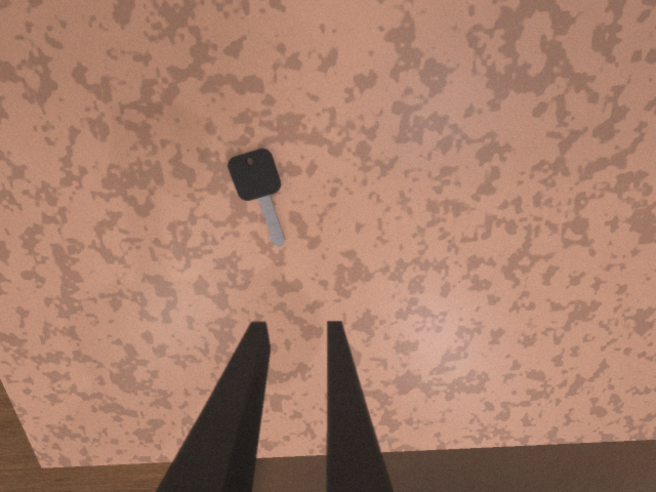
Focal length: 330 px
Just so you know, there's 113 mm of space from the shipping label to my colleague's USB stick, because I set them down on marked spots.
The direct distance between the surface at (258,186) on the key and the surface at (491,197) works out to 132 mm.
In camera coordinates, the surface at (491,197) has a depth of 189 mm.
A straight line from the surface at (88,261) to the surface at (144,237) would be 40 mm long.
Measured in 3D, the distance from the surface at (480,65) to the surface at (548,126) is 50 mm.
